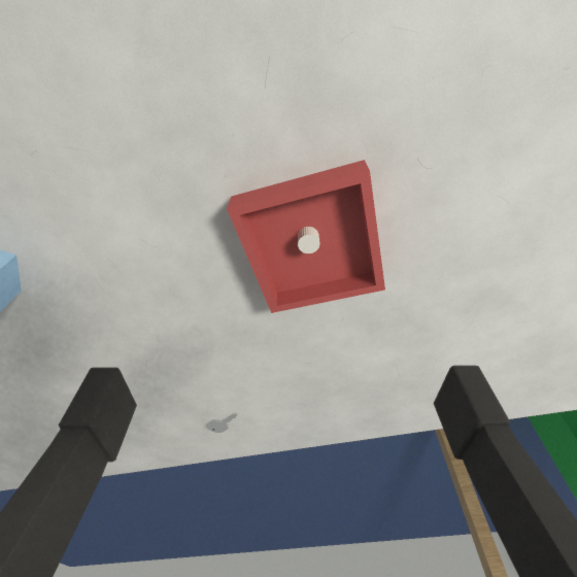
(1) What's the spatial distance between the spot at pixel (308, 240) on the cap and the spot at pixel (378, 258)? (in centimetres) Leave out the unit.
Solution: 5.4
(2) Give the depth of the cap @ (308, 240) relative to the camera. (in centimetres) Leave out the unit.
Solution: 24.8
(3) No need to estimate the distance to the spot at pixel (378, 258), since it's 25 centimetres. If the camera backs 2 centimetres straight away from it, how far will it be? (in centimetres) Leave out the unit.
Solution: 27
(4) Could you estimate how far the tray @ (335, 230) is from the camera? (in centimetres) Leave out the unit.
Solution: 25.5
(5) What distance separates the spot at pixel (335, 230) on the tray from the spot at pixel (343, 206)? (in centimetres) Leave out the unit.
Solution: 2
